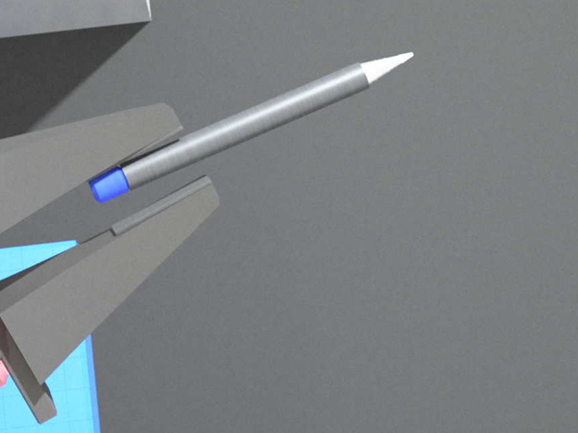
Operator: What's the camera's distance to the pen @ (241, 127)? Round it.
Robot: About 49 cm
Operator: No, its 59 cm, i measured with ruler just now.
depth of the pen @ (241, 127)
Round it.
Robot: 59 cm
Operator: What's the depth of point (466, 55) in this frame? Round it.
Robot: About 175 cm
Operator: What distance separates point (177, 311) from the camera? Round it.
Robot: About 170 cm
